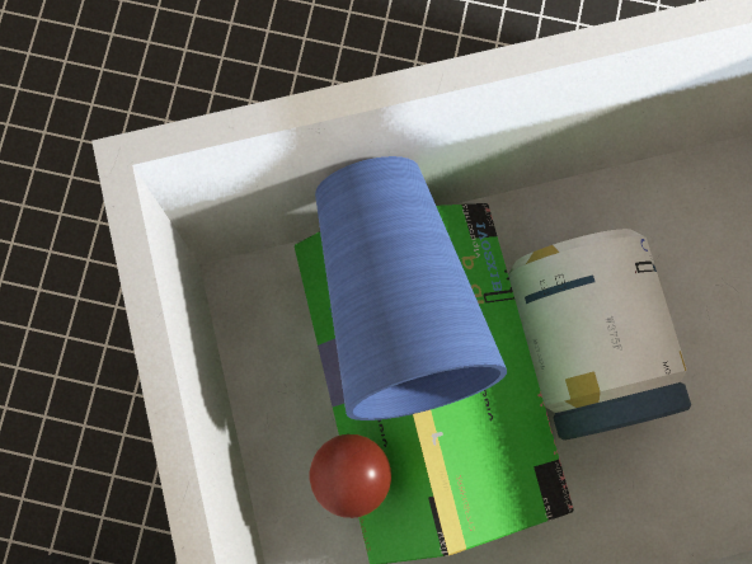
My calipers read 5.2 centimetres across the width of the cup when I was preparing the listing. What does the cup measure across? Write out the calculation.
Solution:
True size = 5.2 cm (from the question)
So the width is 5.2 cm.
